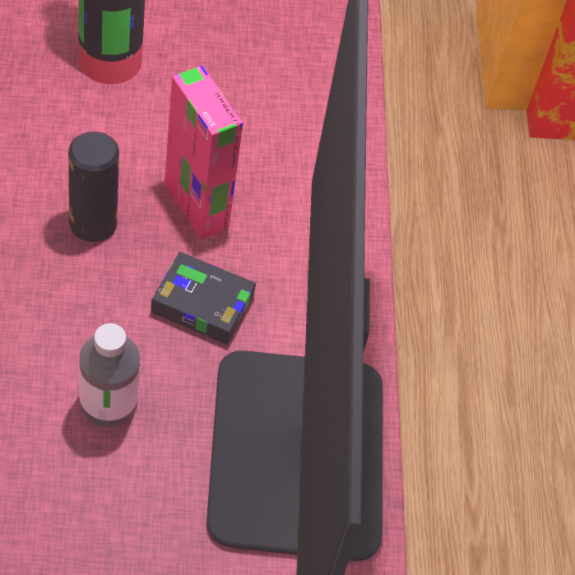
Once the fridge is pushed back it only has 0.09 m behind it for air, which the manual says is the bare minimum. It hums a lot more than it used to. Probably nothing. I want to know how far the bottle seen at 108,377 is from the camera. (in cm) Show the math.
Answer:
Physical size ≈ 5.8 cm
Opposite edges: (79, 375), (138, 375)
Size in the image = 138 − 79 = 59 px
Focal length ≈ 1540 px
Depth = focal length × physical size / size in the image = 1540 × 5.8 / 59 = 151.4 cm
